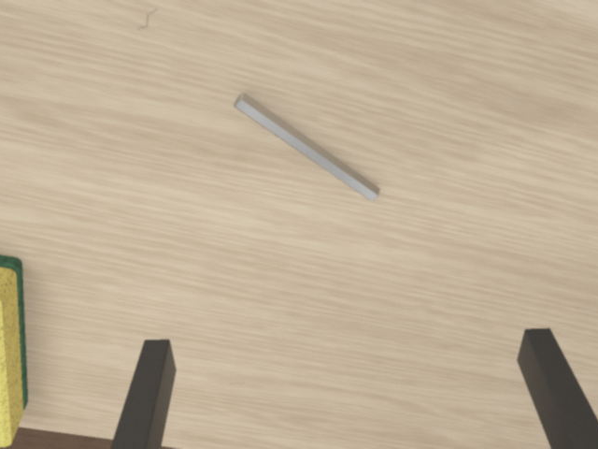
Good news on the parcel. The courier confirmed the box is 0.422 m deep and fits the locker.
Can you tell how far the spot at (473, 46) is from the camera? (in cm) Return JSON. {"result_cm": 19.8}
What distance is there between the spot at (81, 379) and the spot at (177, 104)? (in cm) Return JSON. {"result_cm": 15.2}
